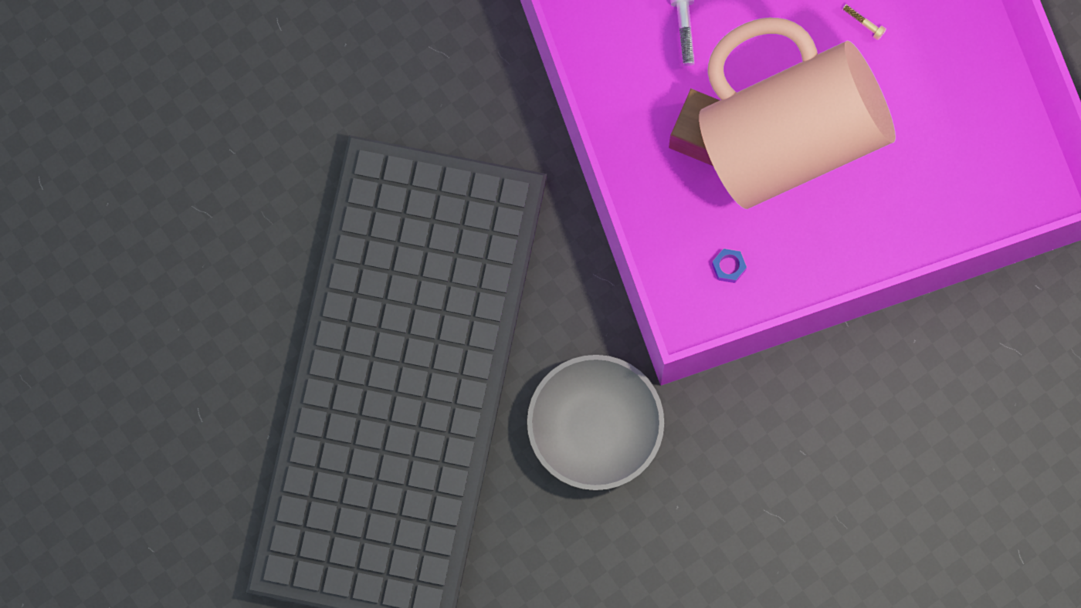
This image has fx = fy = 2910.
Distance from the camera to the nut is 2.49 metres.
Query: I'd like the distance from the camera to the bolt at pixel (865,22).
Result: Roughly 2.53 metres.
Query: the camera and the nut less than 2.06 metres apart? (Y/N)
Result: N.
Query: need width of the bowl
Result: Roughly 0.11 metres.
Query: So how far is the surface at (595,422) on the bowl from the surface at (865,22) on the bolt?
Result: Roughly 0.42 metres.
